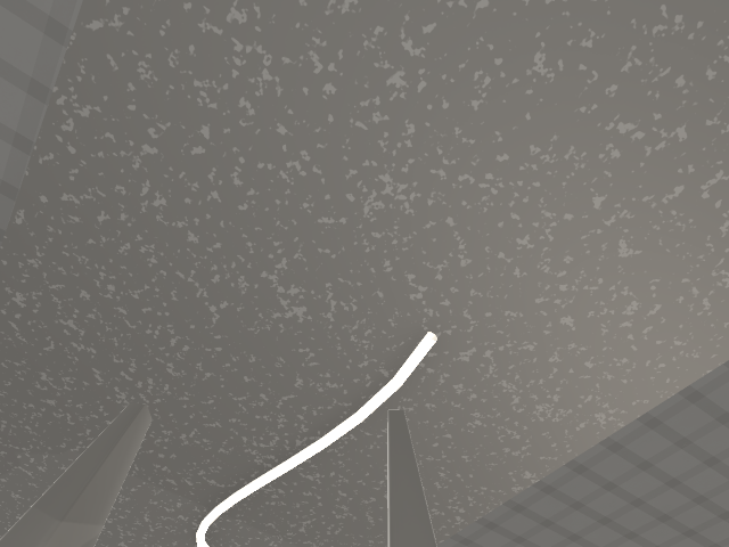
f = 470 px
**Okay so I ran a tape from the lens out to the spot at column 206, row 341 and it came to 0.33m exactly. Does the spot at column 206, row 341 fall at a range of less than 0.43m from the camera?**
Yep.

